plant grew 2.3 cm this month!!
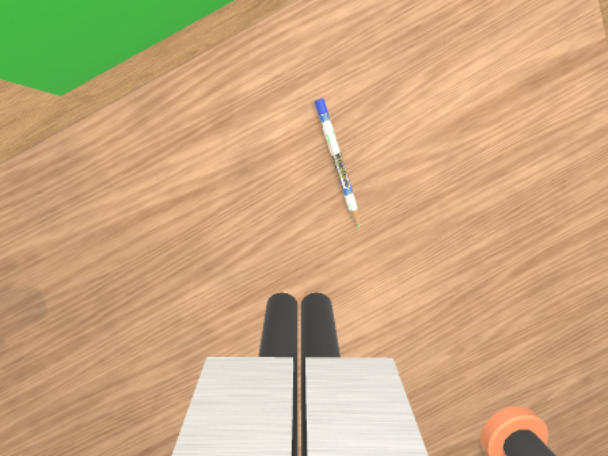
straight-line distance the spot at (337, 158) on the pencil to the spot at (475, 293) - 25 cm
